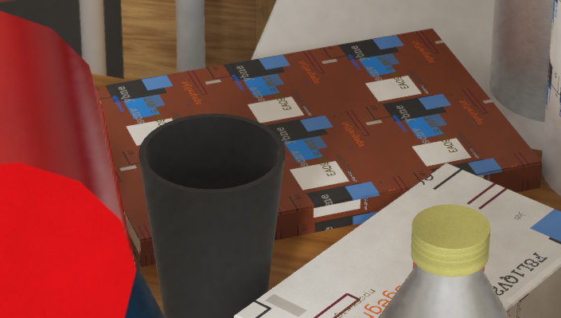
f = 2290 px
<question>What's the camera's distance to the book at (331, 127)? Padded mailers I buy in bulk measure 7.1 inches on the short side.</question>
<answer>around 50.4 inches</answer>
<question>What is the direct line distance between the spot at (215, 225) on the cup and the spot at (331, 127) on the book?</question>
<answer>around 8.3 inches</answer>
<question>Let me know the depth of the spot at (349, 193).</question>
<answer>around 48.3 inches</answer>
